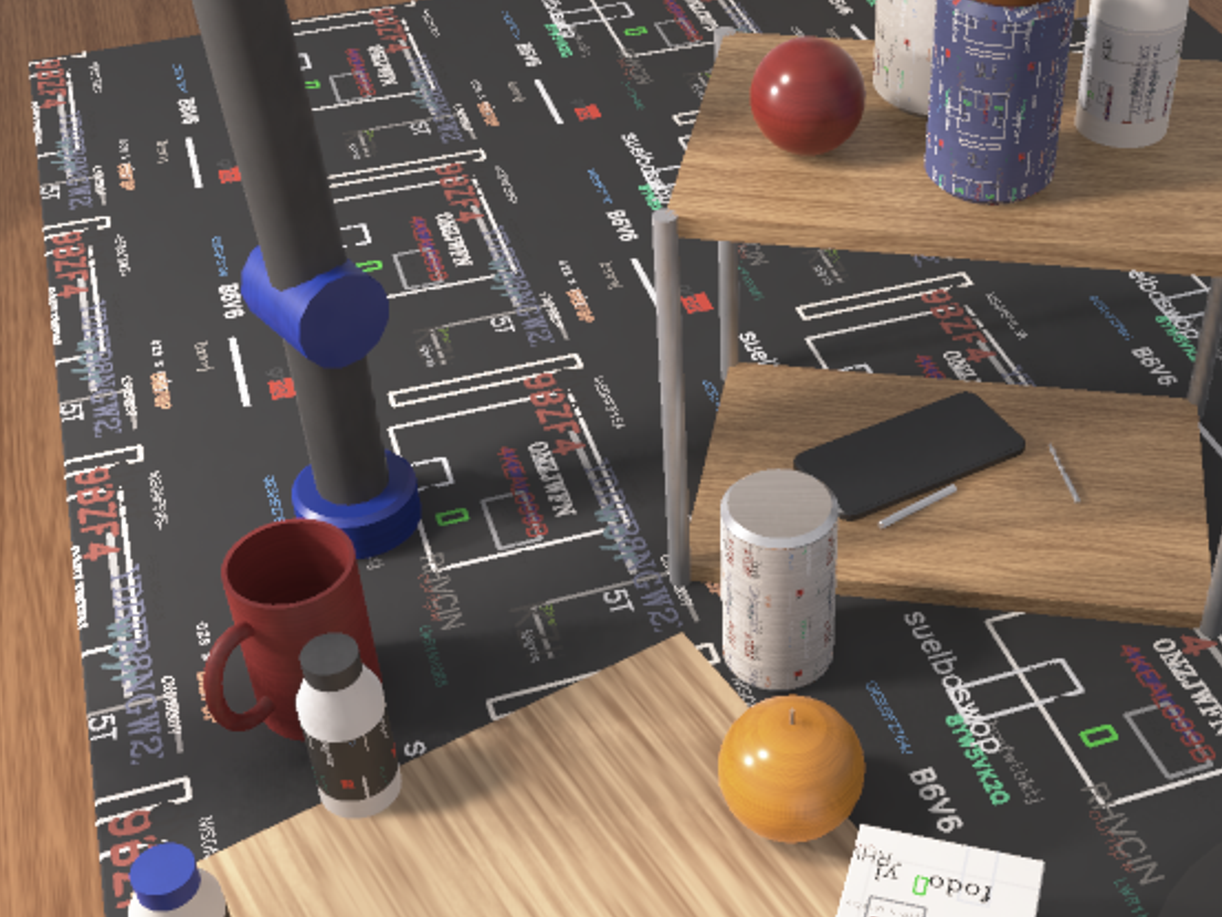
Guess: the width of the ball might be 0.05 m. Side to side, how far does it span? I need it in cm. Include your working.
Distance ~ 93.1 cm
Edge pixels: (766, 136), (848, 55)
Size in the image = sqrt((848 - 766)**2 + (136 - 55)**2) = 115 px
Focal length ~ 1750 px
Actual size = distance * size in the image / focal length = 93.1 * 115 / 1750 = 6.1 cm
